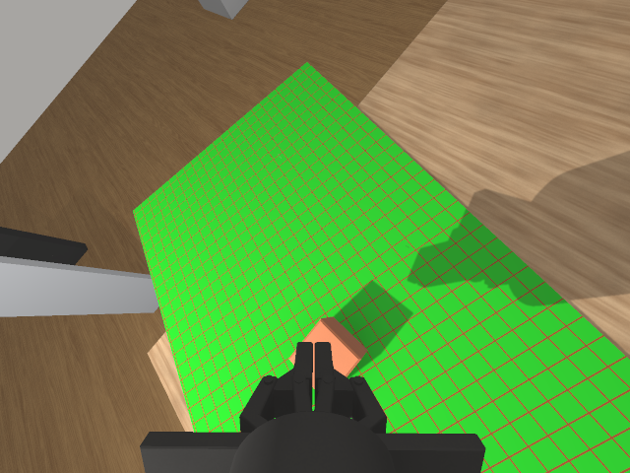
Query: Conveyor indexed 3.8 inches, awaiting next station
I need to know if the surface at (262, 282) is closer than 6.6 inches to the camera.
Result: no
